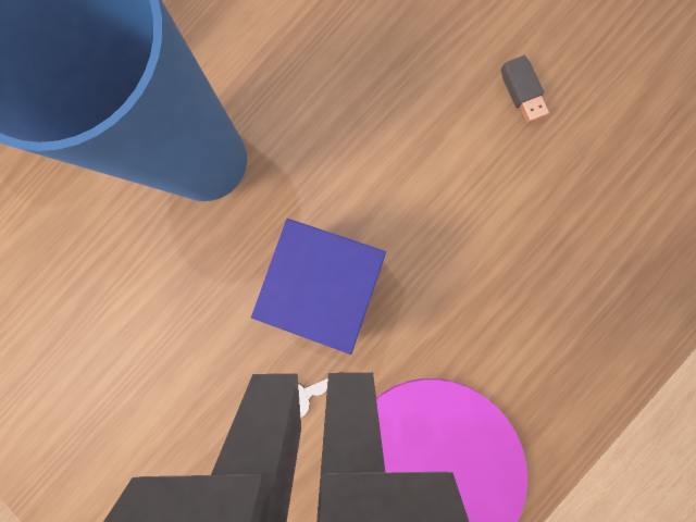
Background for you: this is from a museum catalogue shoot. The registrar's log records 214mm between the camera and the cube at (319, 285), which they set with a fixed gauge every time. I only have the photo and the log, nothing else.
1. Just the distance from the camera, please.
214mm
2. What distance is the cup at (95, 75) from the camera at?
~219mm
